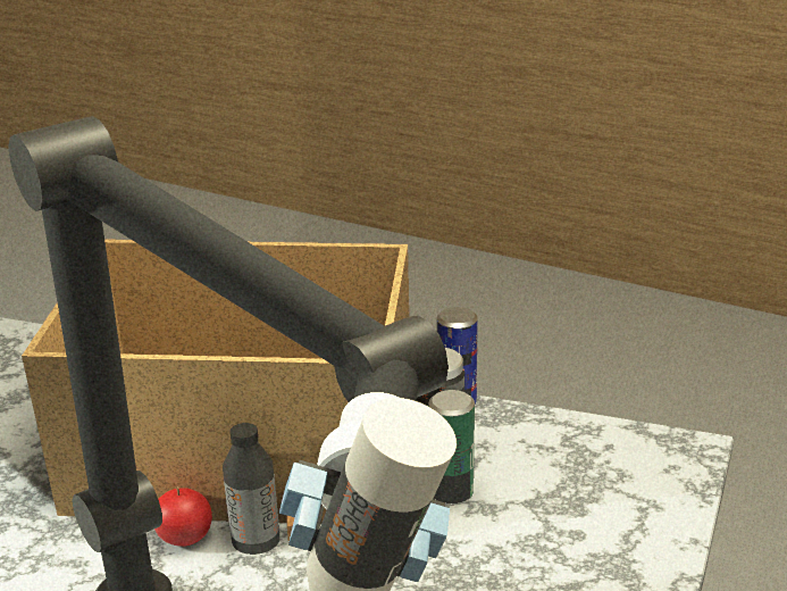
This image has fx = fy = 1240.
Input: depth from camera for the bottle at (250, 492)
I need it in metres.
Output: 1.36
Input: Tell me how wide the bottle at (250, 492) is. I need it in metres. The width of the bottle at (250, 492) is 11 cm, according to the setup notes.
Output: 0.11
